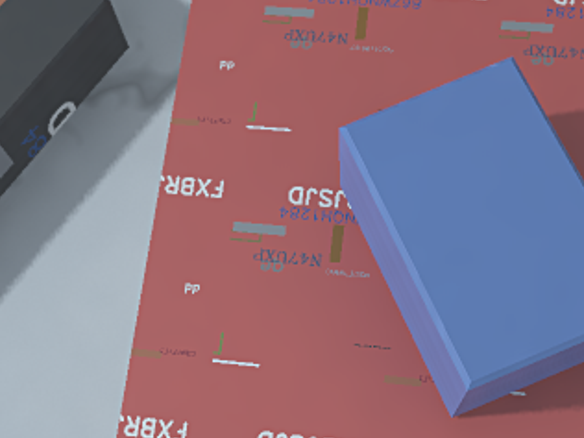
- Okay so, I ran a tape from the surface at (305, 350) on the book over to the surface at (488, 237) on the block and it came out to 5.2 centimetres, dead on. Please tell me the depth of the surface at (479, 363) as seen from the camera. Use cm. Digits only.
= 18.4
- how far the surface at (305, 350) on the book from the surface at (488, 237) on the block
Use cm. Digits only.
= 5.2
